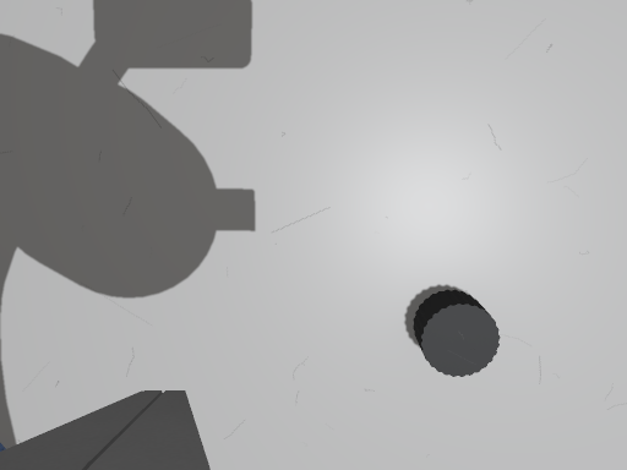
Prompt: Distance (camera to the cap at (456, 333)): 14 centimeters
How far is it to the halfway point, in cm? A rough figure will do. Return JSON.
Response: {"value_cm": 7}

